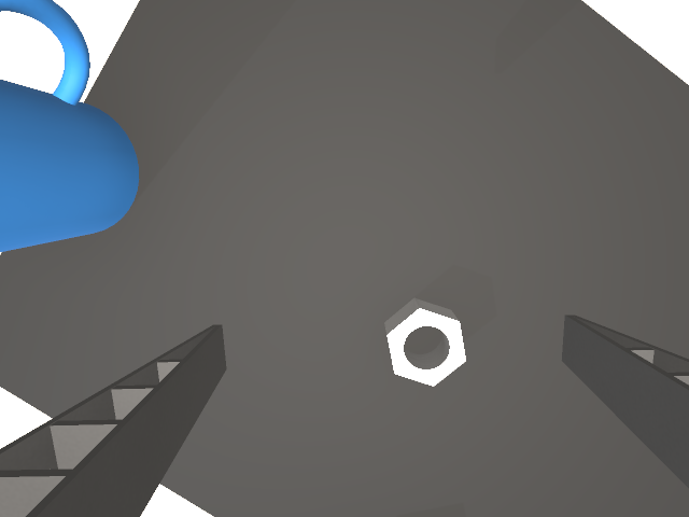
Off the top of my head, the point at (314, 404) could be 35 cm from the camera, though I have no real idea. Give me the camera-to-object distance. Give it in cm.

25.6

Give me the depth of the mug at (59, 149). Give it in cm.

17.1

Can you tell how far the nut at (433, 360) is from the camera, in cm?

23.7

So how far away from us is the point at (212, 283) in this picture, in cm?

24.4

